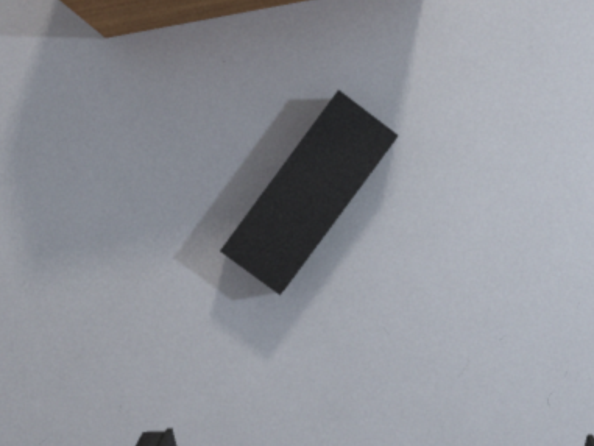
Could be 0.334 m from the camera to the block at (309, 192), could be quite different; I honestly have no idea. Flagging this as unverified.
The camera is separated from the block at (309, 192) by 0.31 m.
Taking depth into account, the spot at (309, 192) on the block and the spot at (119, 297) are 0.129 m apart.
